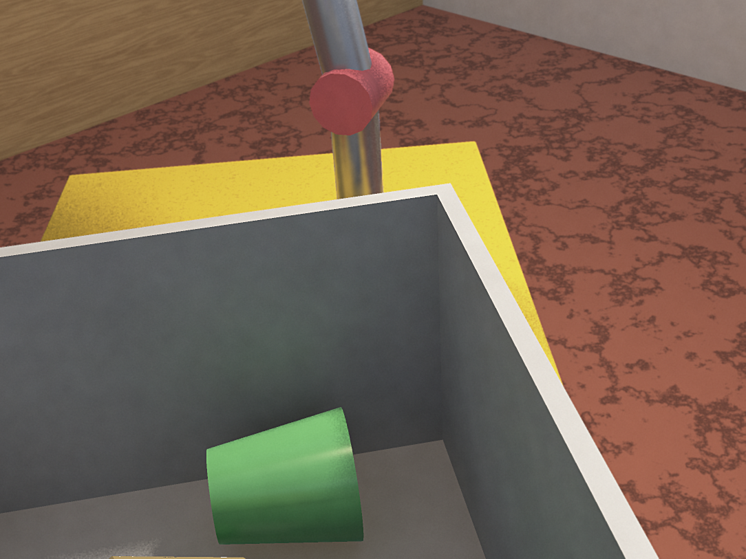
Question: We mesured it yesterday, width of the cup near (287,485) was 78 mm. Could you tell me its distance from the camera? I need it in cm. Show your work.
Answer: Physical size = 7.8 cm (given)
Edge pixels: (210, 494), (356, 473)
Apparent size = sqrt((356 - 210)^2 + (494 - 473)^2) = 148 px
Focal length: about 960 px
Depth = focal length * physical size / apparent size = 960 * 7.8 / 148 = 50.6 cm
